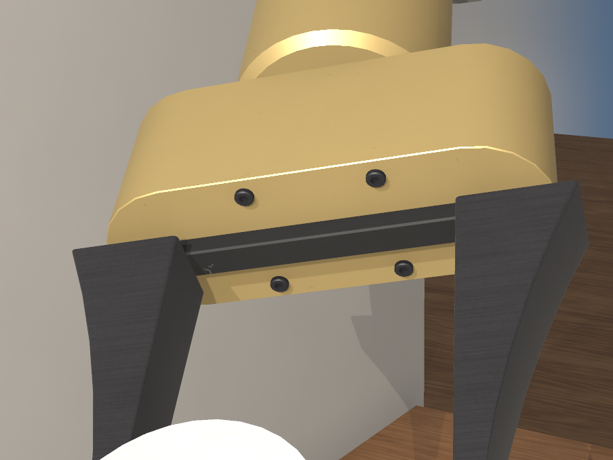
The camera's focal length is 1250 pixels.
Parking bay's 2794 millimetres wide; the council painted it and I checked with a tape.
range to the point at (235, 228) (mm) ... 322
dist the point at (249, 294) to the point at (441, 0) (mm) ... 107
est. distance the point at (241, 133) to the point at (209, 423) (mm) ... 125
